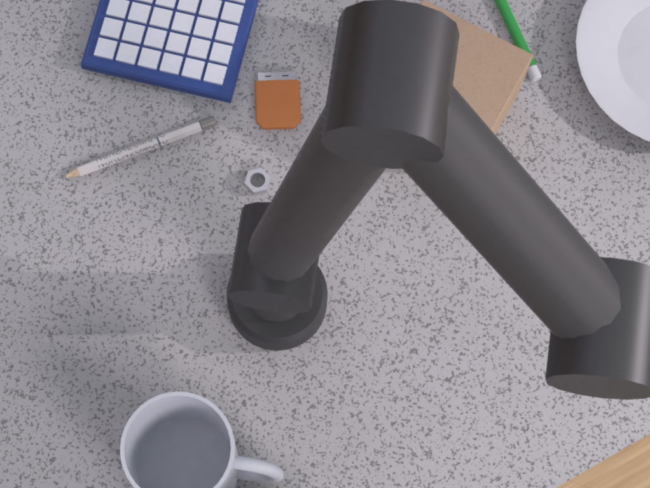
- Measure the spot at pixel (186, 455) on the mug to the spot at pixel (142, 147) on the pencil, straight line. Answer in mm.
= 259
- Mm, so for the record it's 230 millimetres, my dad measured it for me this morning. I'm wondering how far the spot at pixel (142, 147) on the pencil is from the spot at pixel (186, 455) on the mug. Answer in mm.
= 230
